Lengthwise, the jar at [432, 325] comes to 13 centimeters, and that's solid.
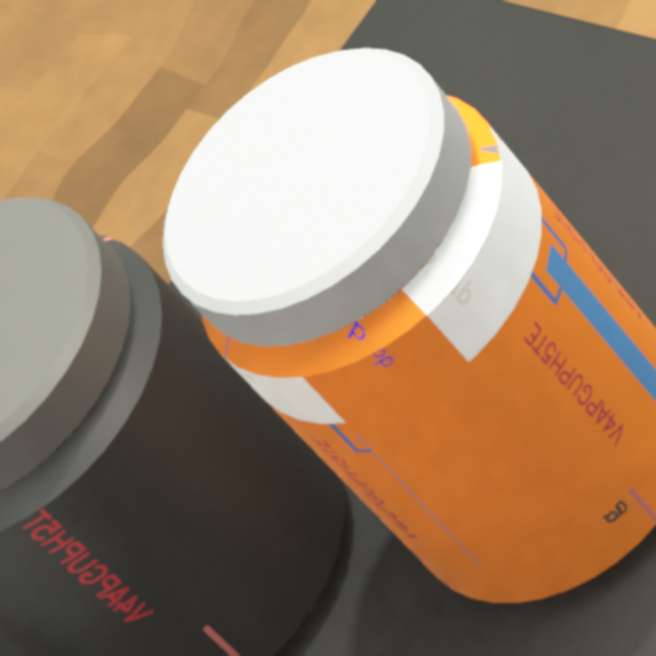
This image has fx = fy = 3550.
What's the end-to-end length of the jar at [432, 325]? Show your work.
True span = 13.0 cm (given)
No estimate is needed, so the answer is 13.0 cm.
